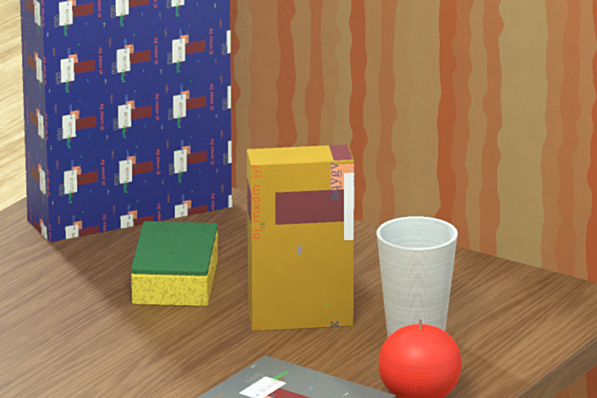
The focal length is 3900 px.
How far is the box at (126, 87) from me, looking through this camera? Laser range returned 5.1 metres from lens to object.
5.1 metres.
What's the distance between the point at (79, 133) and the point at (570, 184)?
Around 0.66 metres.
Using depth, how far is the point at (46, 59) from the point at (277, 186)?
Around 0.41 metres.
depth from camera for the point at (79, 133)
Around 5.09 metres.
